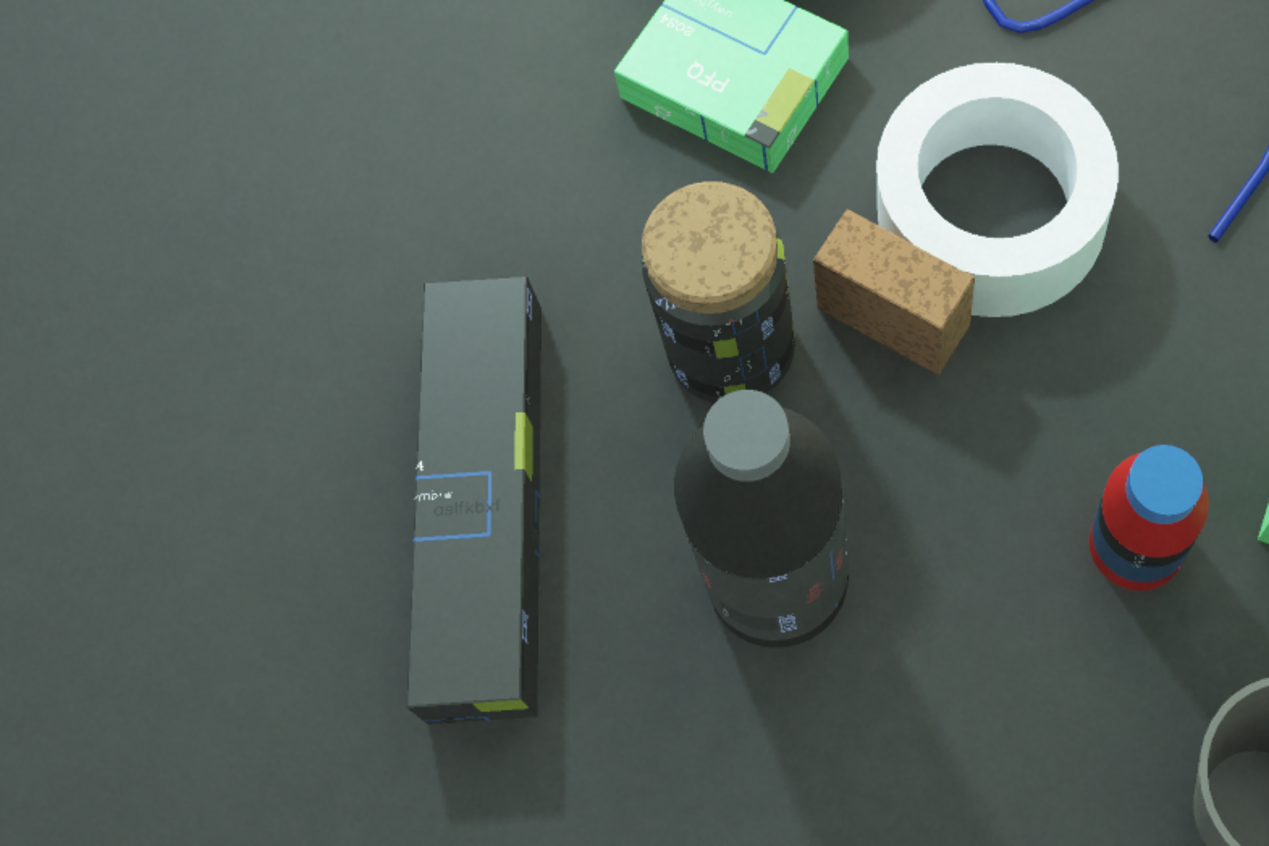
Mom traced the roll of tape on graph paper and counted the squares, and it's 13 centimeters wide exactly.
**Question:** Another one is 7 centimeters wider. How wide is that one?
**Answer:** It works out to 20 centimeters.

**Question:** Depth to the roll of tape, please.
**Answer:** Depth: 95.3 centimeters.

